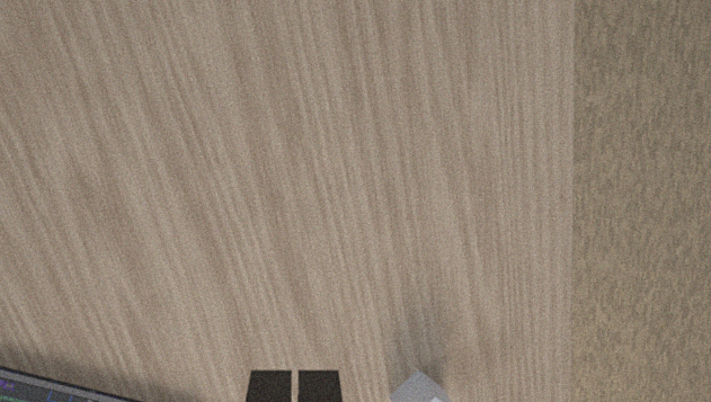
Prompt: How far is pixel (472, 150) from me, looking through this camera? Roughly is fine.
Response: approximately 30 centimeters

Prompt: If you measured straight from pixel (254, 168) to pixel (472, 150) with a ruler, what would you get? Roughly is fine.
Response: approximately 13 centimeters

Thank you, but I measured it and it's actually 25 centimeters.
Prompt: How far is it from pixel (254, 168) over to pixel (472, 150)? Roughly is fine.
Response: 25 centimeters

